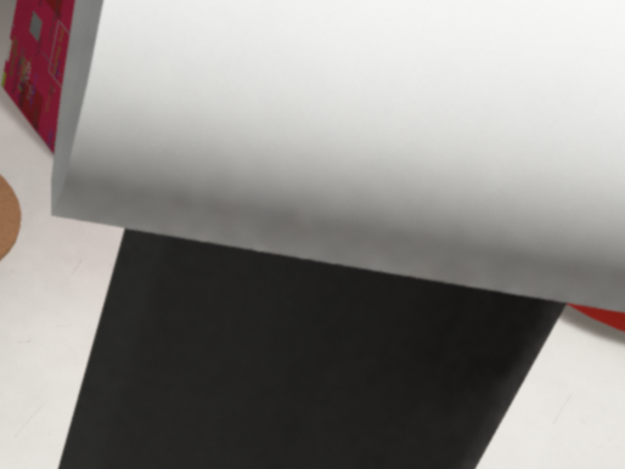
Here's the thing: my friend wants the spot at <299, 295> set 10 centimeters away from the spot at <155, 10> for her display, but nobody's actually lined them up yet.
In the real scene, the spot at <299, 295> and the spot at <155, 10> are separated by 9 centimeters, point to point.
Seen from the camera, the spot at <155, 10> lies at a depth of 35 centimeters.
